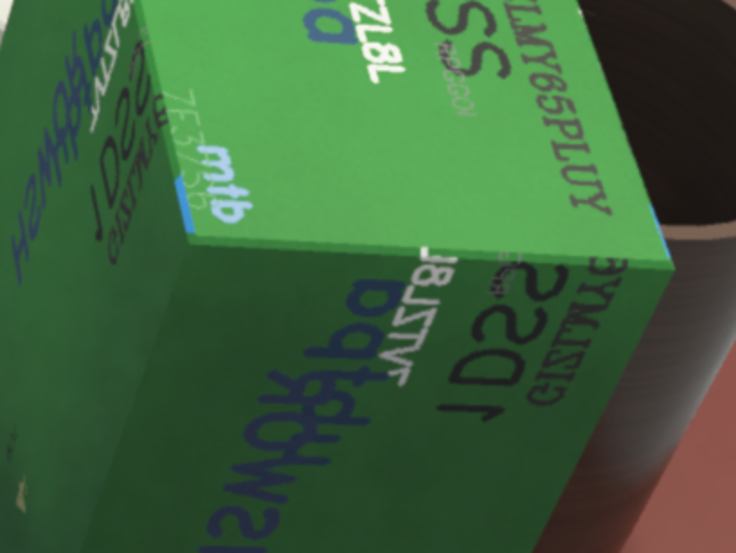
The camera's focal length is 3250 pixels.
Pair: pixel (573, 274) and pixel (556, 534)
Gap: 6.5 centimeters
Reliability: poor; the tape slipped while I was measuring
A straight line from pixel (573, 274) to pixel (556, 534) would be 16.8 centimeters long.
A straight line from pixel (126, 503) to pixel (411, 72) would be 6.8 centimeters long.
